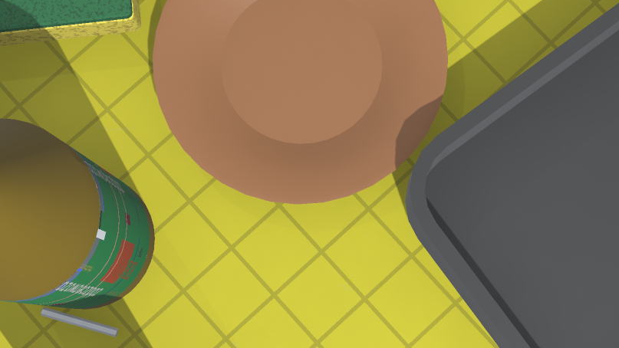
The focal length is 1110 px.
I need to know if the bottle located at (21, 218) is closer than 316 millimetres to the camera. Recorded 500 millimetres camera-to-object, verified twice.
No
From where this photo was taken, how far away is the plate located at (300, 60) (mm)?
721 millimetres
